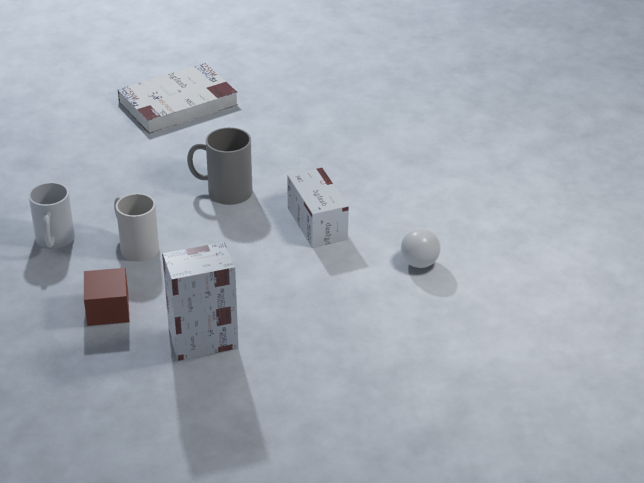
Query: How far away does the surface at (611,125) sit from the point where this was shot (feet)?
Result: approximately 8 feet
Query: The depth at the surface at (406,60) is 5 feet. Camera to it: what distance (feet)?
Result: 5 feet
